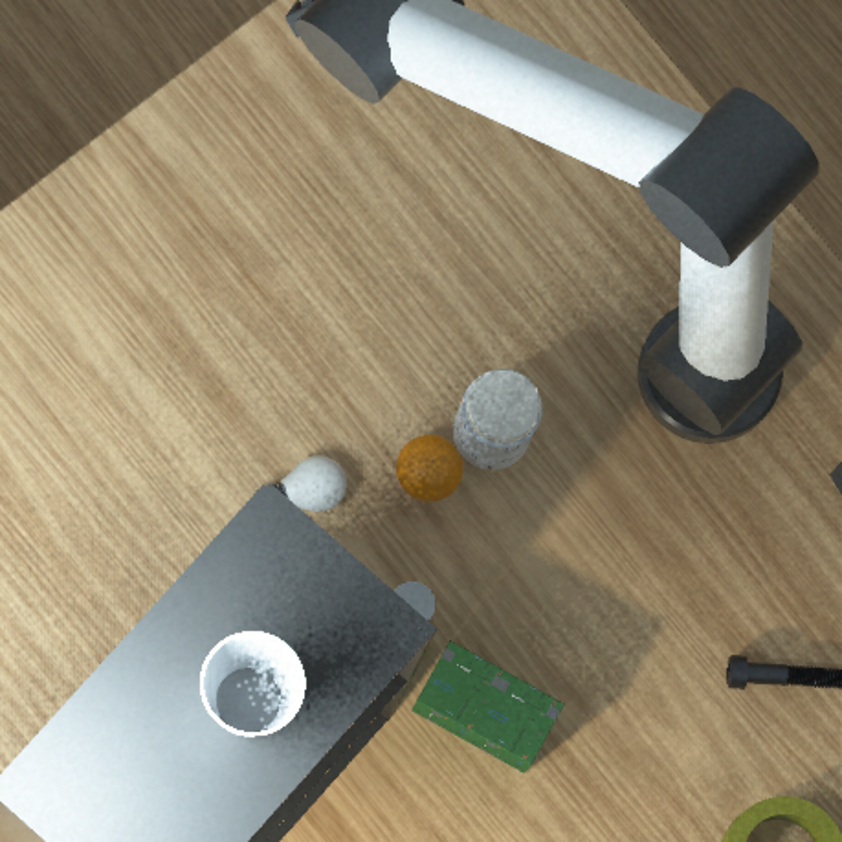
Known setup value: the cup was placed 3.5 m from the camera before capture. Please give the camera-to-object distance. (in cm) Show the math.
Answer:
Distance = 350.0 cm (your figure)
No estimate is needed, so the answer is 350.0 cm.
